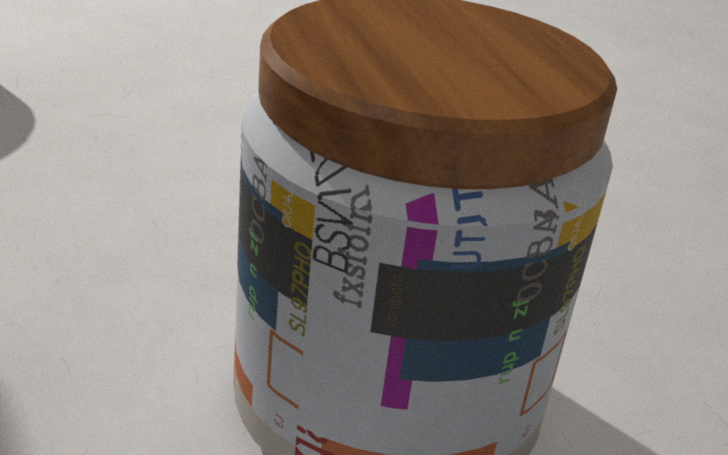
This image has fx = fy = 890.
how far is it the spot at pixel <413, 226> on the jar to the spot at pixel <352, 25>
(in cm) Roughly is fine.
roughly 6 centimetres
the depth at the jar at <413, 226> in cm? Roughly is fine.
roughly 17 centimetres
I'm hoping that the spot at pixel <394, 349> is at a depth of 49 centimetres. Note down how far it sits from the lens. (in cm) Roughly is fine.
roughly 19 centimetres
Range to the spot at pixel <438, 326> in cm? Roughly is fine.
roughly 18 centimetres
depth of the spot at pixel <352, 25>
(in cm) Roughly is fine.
roughly 20 centimetres
